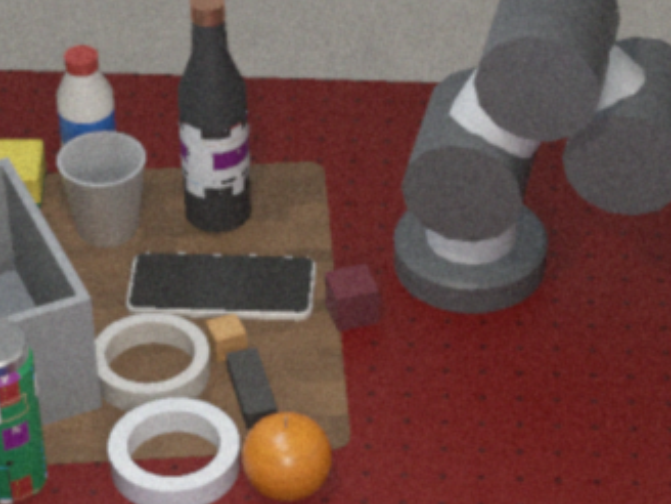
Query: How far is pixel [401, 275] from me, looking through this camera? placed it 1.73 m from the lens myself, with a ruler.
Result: 1.73 m
